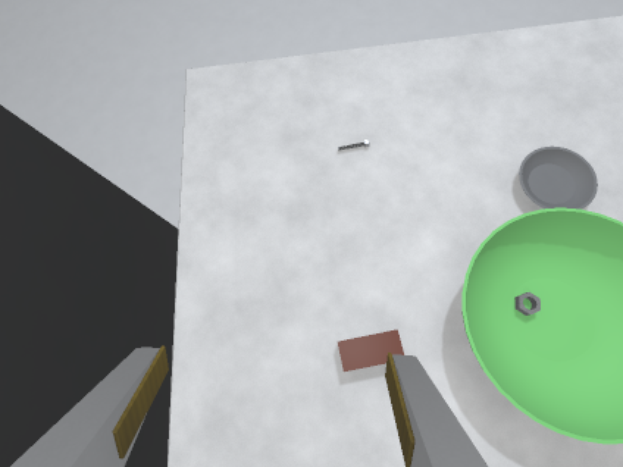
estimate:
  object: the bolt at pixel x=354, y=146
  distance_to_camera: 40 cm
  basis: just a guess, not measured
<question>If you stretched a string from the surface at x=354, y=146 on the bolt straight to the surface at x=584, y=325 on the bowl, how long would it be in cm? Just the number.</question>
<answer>29.4</answer>
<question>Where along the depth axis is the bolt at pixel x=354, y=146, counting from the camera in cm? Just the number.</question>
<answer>42.9</answer>
